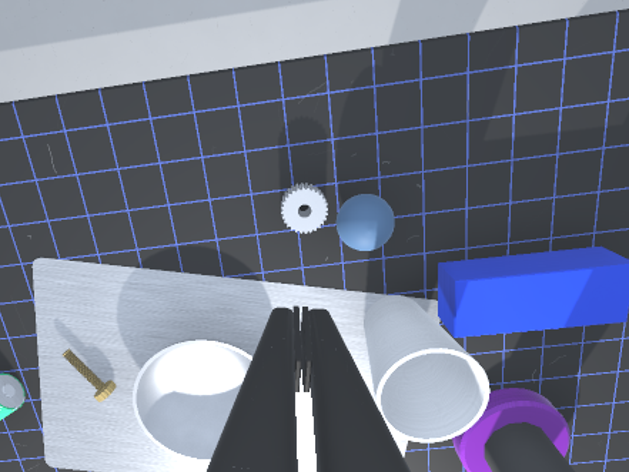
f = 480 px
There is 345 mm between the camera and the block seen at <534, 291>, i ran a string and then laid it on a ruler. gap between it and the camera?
345 mm
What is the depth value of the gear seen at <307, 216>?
338 mm
